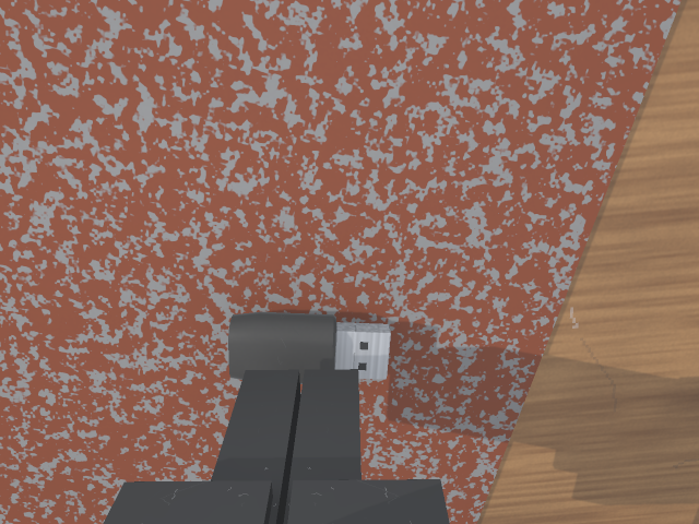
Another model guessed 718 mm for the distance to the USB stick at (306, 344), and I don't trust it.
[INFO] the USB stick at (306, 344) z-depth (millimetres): 112
